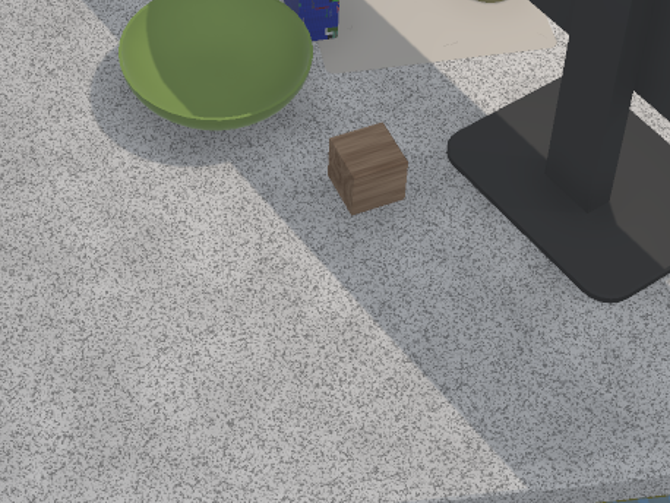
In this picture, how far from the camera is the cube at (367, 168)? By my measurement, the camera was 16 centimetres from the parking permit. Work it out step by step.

Physical size ≈ 6.9 cm
Edge pixels: (331, 179), (405, 156)
Apparent size = √((405 − 331)² + (179 − 156)²) = 77 px
Focal length ≈ 1870 px
Depth = focal length × physical size / apparent size = 1870 × 6.9 / 77 = 167.6 cm
